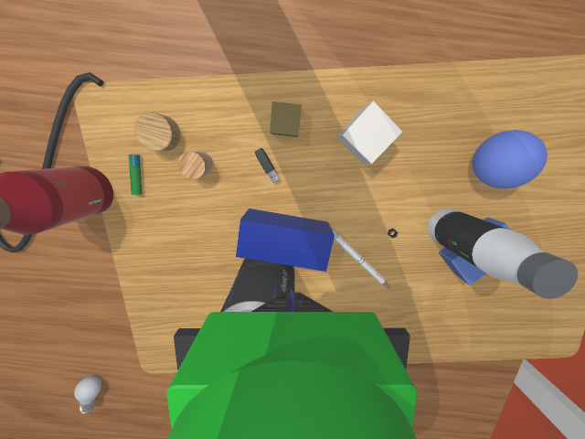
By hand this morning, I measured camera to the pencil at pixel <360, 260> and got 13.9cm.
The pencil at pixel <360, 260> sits 13.9cm from the camera.
